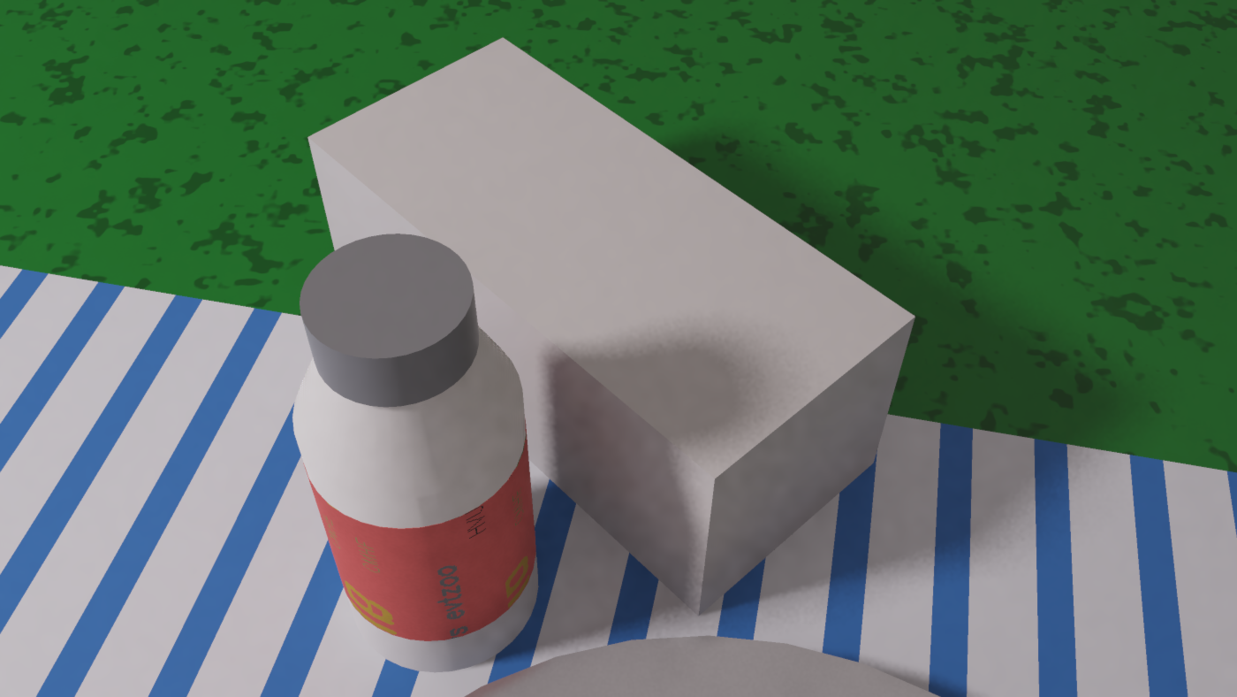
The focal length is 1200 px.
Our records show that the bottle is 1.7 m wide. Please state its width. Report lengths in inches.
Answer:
Roughly 1.7 in. The 1.7 m figure must have the wrong number or unit.
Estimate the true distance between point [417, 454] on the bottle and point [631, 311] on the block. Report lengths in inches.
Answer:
Around 2.8 in.
